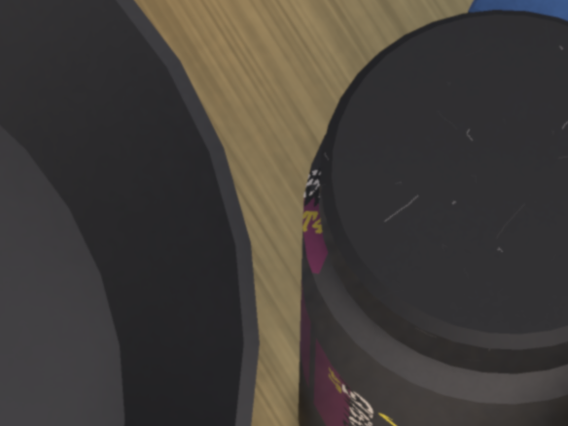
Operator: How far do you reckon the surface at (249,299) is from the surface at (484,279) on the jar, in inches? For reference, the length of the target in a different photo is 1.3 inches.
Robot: 3.5 inches
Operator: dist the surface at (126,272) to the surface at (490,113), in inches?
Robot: 5 inches
